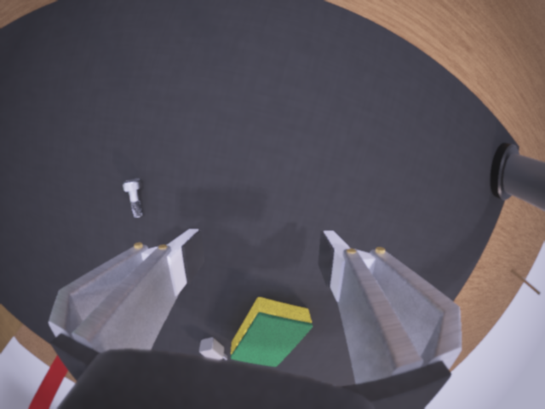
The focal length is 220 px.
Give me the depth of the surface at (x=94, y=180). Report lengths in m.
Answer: 0.181
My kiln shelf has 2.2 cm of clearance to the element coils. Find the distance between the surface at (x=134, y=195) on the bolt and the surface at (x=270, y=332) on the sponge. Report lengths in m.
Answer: 0.206
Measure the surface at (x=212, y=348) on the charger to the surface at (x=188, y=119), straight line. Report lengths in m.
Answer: 0.278
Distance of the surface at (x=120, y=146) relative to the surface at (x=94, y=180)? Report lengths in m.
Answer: 0.054
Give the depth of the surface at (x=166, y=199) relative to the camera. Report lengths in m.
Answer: 0.194
